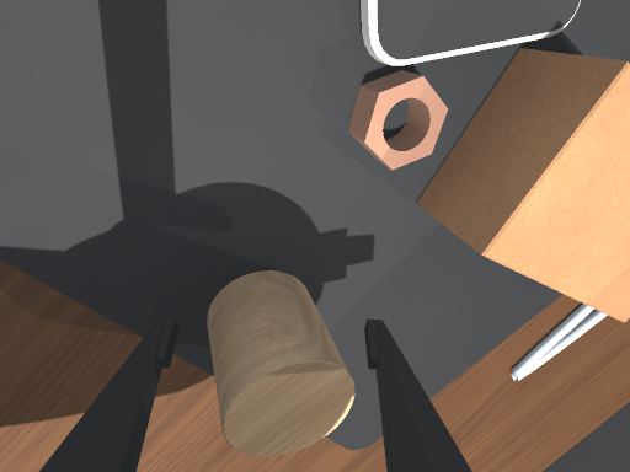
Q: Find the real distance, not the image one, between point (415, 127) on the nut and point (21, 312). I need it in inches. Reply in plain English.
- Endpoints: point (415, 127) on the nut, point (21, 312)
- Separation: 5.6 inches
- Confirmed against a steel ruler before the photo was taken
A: The straight-line distance between point (415, 127) on the nut and point (21, 312) is 5.6 inches.
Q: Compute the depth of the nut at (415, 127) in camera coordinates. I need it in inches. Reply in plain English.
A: Seen from the camera, the nut at (415, 127) lies at a depth of 5.3 inches.
